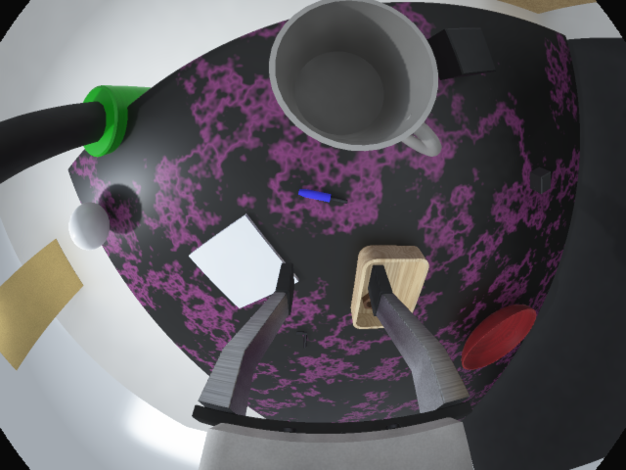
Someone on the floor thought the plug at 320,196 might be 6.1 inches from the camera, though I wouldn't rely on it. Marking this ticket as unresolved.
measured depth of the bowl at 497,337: 13.4 inches
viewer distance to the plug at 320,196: 8.5 inches
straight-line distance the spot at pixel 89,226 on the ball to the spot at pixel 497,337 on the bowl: 28.7 inches
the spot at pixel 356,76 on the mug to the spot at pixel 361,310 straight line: 10.9 inches
